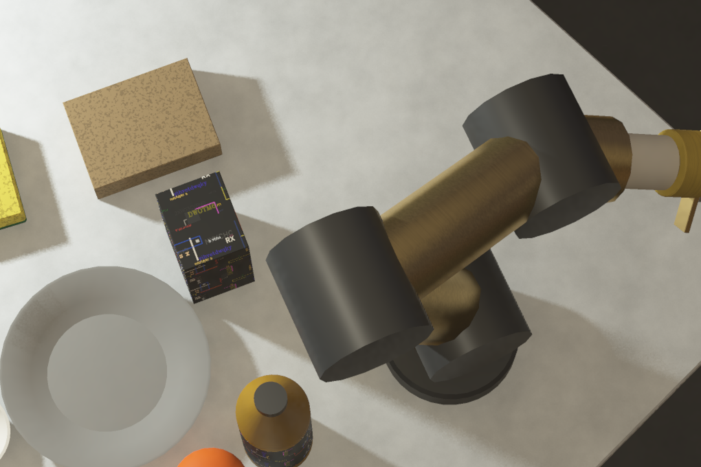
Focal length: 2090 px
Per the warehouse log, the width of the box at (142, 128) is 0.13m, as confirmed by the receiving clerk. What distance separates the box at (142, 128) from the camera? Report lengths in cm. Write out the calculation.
Physical span ≈ 13.0 cm, as given
Opposite edges: (80, 150), (205, 105)
Apparent span = √((205 - 80)² + (150 - 105)²) = 133 px
Distance = focal length · physical span / apparent span = 2090 · 13.0 / 133 = 204.3 cm
